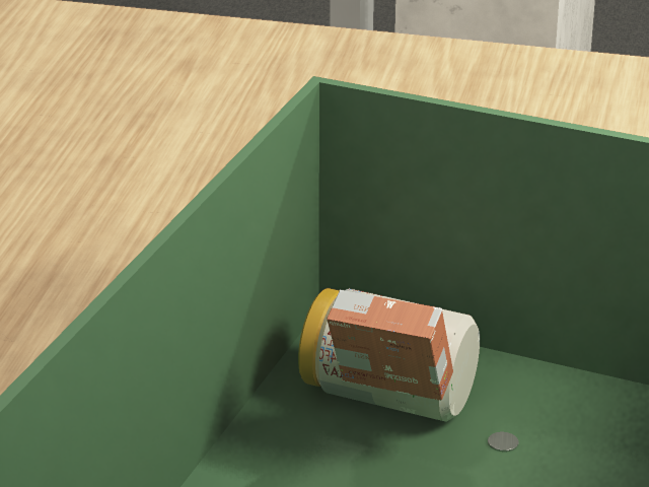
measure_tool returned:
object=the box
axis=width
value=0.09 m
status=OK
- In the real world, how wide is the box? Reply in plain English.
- From what you told me, 0.09 m.
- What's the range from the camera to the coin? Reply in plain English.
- 1.47 m.
